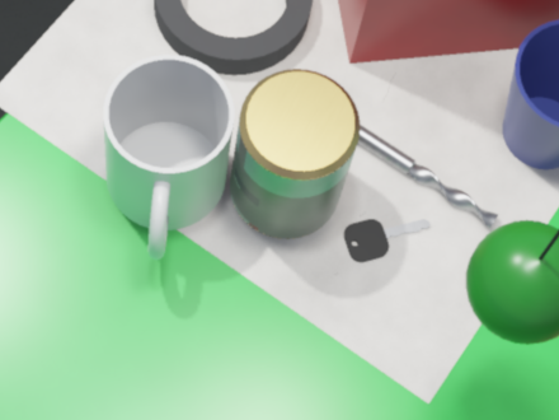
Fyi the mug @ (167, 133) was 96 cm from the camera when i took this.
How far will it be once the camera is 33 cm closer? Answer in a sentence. That comes to 63 cm.
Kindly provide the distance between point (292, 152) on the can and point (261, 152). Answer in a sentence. In the real scene, point (292, 152) on the can and point (261, 152) are separated by 1.8 cm, point to point.
